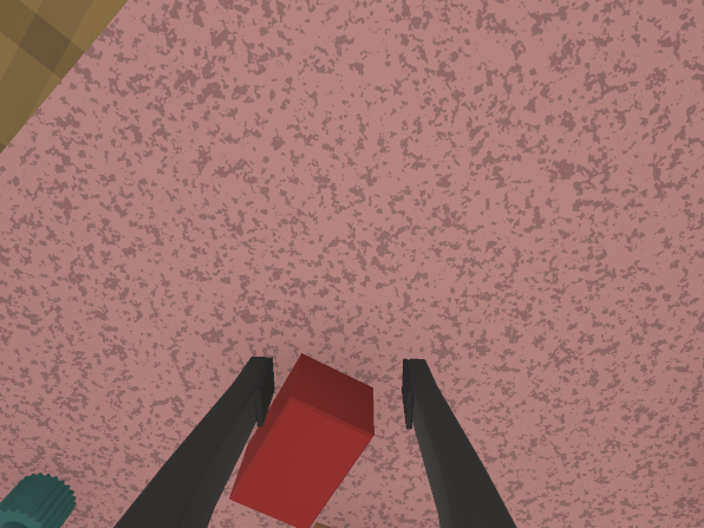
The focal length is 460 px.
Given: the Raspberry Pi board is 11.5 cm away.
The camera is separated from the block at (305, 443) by 16 cm.
